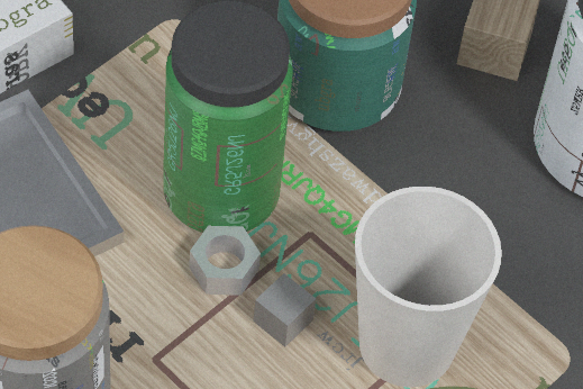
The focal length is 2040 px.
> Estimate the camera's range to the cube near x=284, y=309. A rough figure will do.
104 centimetres
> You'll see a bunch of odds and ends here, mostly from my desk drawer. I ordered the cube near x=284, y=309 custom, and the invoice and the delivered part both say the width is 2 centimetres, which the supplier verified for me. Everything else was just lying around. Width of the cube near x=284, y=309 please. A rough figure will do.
2 centimetres
